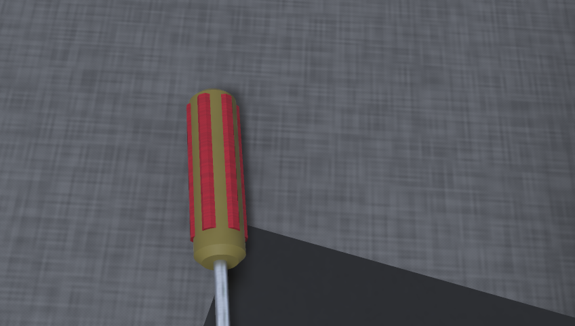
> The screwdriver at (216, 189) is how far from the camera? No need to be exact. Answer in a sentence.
It's roughly 14 inches from the lens.
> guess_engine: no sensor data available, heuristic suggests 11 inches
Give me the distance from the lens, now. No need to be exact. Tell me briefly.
Maybe 14 inches.
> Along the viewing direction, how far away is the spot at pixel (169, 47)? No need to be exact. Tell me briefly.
Estimated at 17 inches.
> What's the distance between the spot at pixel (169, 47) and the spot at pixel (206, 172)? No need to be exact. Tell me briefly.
Just about 3 inches.
